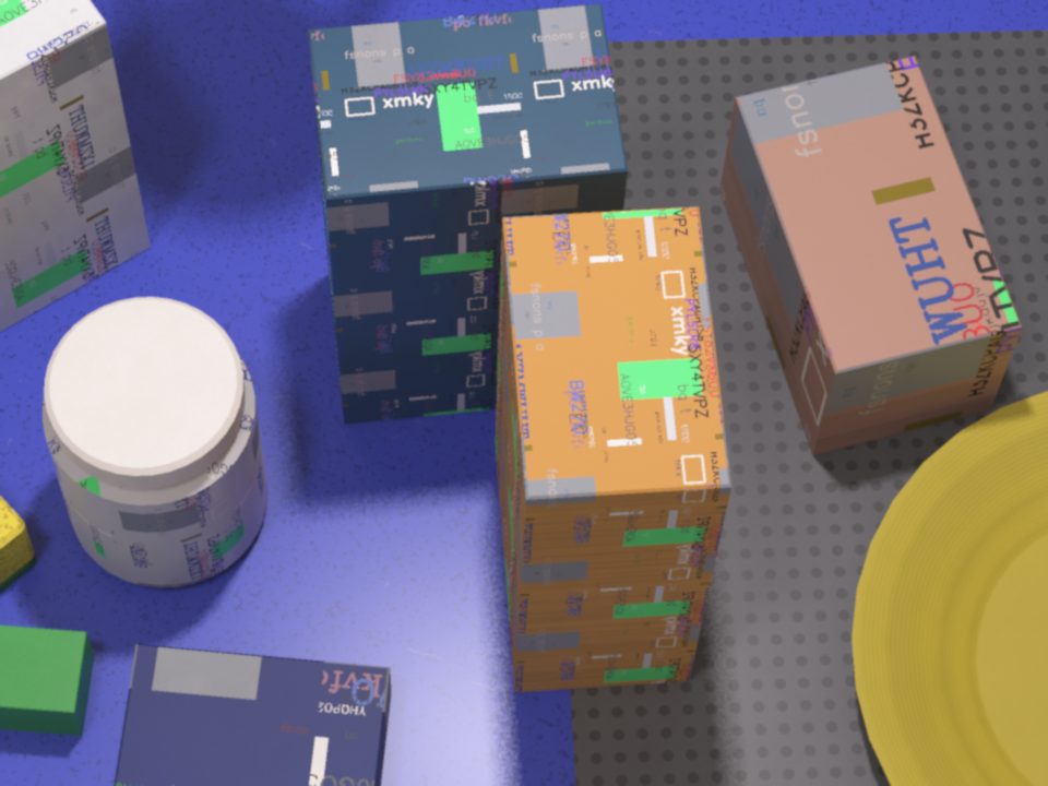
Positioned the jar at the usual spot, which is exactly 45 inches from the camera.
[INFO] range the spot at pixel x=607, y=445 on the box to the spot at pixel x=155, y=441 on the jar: 8 inches
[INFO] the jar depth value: 45 inches
